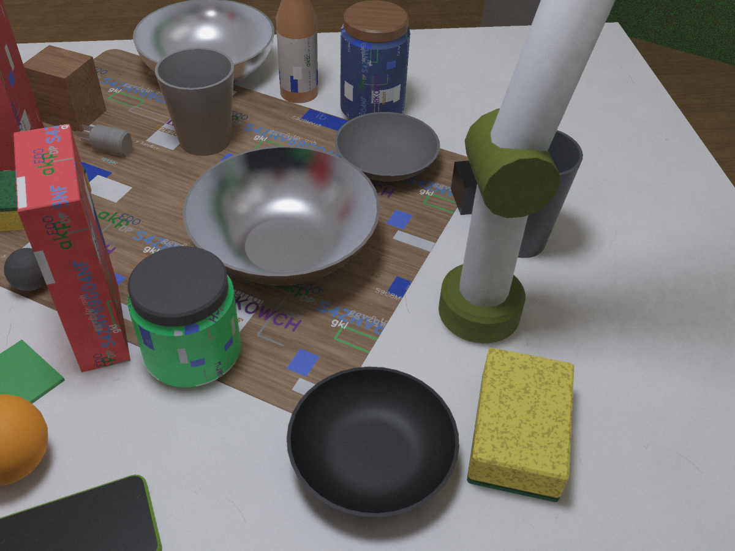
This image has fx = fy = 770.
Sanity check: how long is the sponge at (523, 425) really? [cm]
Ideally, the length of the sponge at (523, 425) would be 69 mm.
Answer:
11.3cm
